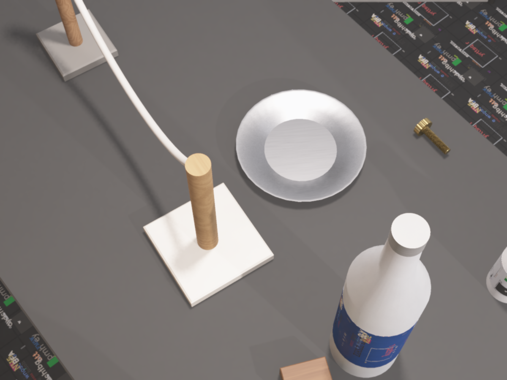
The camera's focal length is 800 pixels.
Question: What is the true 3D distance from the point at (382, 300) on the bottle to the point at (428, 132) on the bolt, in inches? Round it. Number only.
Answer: 14

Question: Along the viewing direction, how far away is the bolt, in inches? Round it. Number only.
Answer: 39

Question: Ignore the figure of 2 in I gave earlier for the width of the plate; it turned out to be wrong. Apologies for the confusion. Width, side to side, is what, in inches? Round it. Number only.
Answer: 6

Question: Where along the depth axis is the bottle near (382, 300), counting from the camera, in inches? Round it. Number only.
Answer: 27

